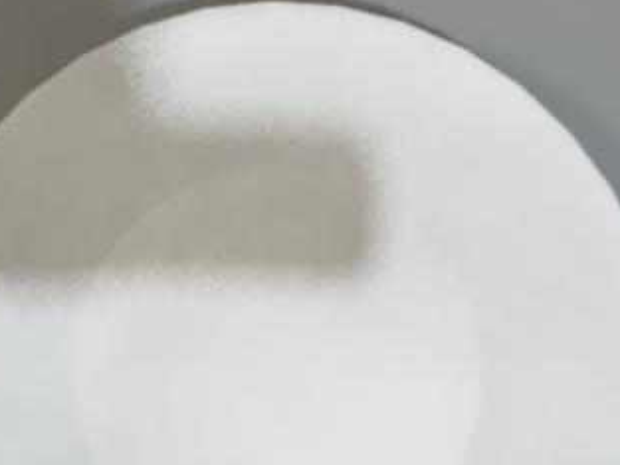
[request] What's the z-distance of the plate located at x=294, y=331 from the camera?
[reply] 27.4 cm.
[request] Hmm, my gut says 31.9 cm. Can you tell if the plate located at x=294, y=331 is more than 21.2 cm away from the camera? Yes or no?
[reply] Yes.
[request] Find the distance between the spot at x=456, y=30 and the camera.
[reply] 27.6 cm.
